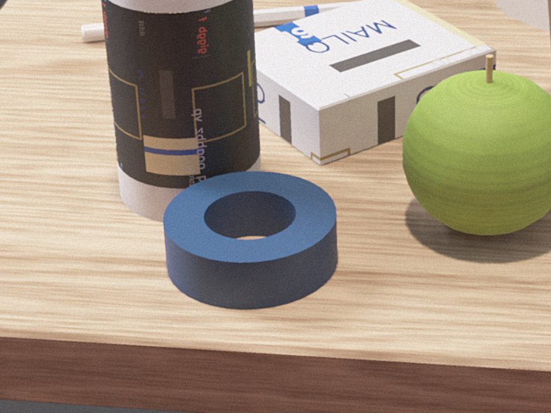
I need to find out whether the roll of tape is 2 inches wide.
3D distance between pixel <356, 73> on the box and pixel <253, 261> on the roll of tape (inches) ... 5.1
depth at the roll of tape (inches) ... 21.2
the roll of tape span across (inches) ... 2.3
